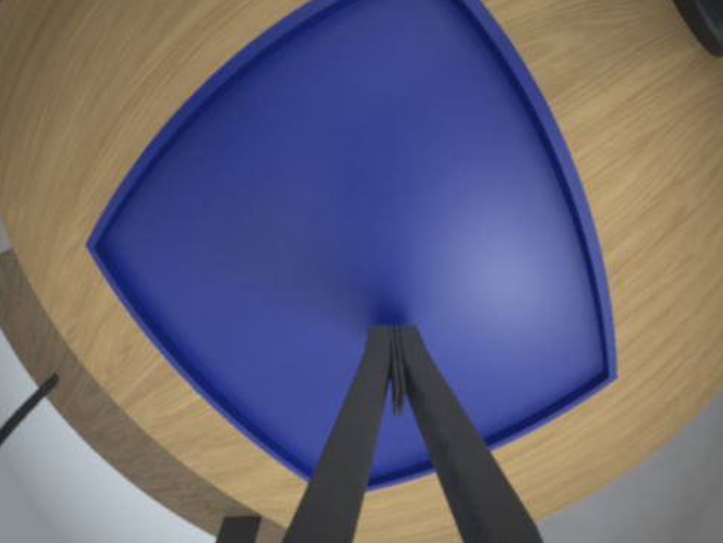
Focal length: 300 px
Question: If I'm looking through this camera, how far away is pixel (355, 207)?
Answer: Pixel (355, 207) has a depth from the camera of 4.3 inches.

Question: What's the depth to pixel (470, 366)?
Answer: The distance from the camera to pixel (470, 366) is 5.2 inches.

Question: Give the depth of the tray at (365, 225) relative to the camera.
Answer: The distance from the camera to the tray at (365, 225) is 4.4 inches.

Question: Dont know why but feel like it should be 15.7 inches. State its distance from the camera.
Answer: Relative to the camera, the tray at (365, 225) sits at a depth of 4.4 inches.

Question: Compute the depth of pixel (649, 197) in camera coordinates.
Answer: The distance from the camera to pixel (649, 197) is 3.8 inches.

